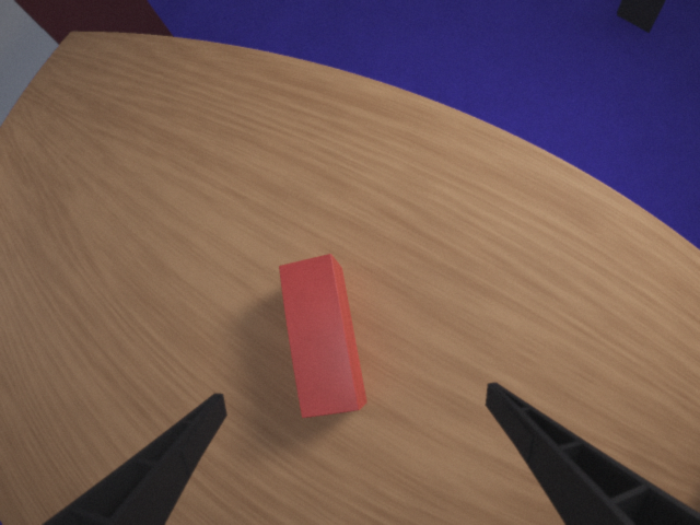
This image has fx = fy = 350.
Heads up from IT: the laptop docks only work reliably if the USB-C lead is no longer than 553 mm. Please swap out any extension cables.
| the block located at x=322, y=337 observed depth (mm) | 220 |
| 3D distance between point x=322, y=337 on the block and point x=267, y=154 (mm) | 184 |
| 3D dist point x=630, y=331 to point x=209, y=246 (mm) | 364 |
